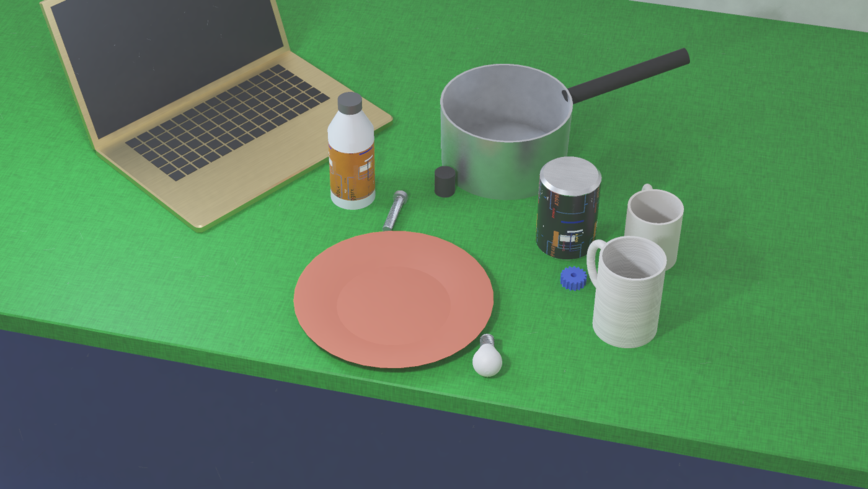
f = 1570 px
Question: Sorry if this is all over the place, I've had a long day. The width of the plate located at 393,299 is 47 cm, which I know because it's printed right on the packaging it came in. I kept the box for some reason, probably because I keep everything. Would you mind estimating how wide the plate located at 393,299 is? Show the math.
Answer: Actual span = 47.0 cm (as stated)
No estimate is needed, so the answer is 47.0 cm.
